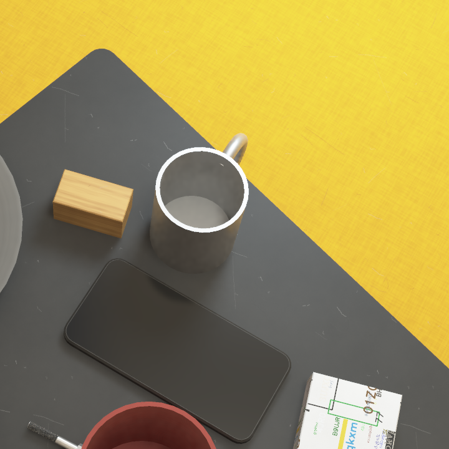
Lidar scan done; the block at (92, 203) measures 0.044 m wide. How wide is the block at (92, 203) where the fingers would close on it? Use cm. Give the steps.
Actual span = 4.4 cm (your figure)
Answer: 4.4 cm
